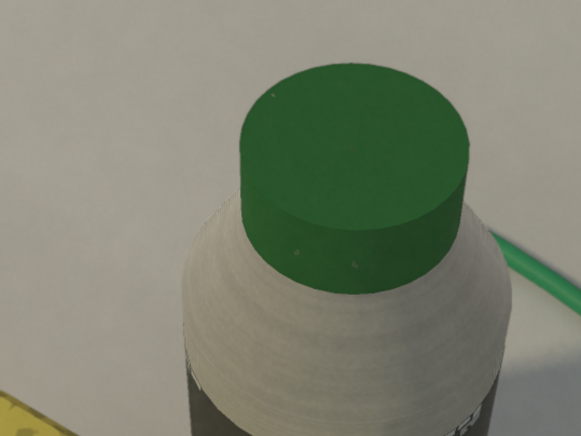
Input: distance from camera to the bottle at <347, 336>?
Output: In camera coordinates, the bottle at <347, 336> has a depth of 7.9 inches.
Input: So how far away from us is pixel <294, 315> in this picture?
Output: The depth of pixel <294, 315> is 8 inches.
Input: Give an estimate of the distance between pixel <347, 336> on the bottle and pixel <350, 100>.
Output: Pixel <347, 336> on the bottle and pixel <350, 100> are 1.2 inches apart.
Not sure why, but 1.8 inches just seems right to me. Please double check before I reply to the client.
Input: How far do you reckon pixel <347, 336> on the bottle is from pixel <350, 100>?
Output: A string stretched from pixel <347, 336> on the bottle to pixel <350, 100> would measure 1.2 inches.
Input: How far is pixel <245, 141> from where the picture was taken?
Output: The distance between the lens and pixel <245, 141> is 7.8 inches.
